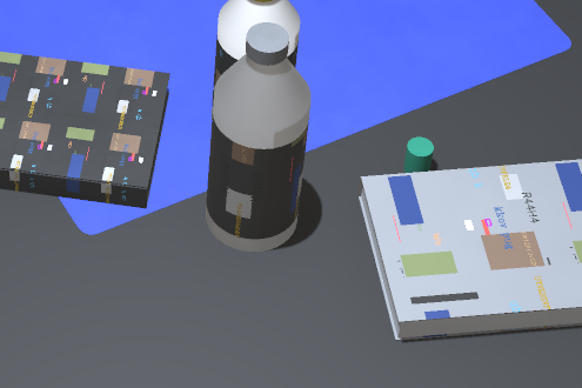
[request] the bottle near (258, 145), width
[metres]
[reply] about 0.07 meters
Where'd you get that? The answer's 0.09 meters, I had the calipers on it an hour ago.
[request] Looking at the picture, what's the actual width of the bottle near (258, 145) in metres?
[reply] 0.09 meters
